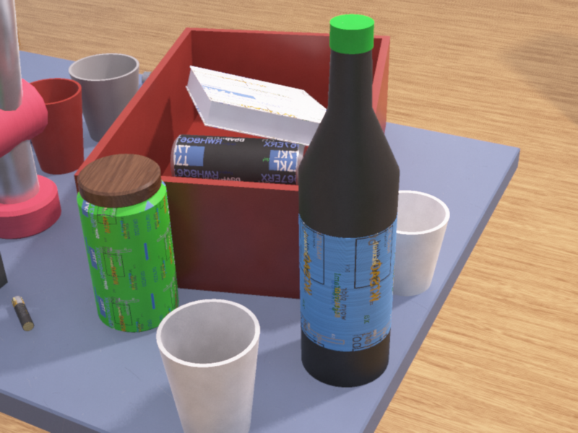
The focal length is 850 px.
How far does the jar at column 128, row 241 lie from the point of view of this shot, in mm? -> 706 millimetres
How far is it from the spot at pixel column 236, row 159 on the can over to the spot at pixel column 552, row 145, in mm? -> 1984 millimetres
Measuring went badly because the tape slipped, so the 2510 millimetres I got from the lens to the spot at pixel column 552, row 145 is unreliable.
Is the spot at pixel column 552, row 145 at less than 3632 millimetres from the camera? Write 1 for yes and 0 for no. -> 1
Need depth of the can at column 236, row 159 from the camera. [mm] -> 841 millimetres
